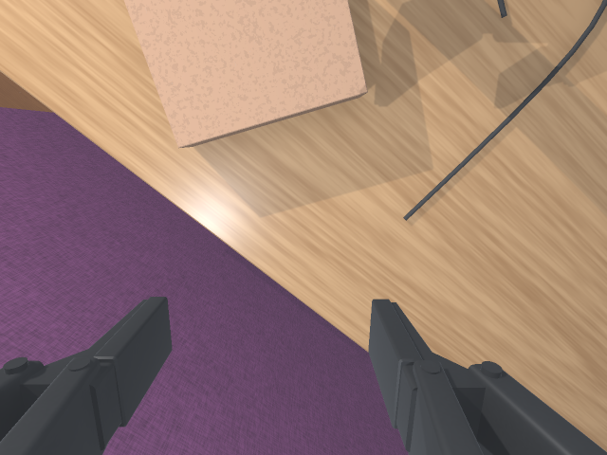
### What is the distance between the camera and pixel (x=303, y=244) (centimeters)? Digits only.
39.7

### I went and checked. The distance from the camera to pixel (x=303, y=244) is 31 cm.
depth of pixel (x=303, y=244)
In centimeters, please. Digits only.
31

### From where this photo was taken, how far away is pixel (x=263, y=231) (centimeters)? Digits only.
30.6

